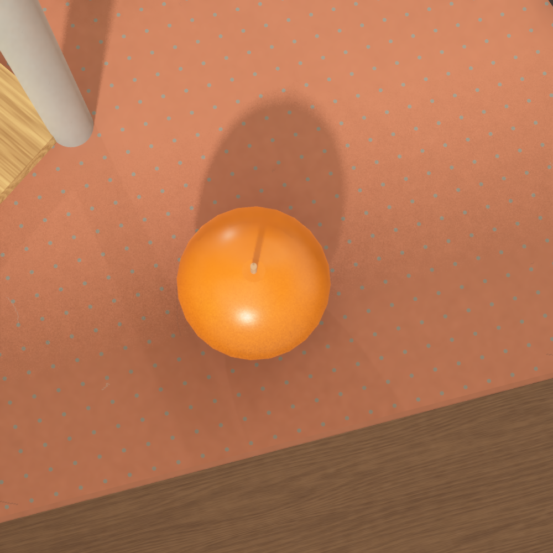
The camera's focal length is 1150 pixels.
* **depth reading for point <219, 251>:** 45 cm
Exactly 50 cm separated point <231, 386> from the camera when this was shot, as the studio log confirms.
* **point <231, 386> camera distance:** 50 cm
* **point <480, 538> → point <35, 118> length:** 86 cm
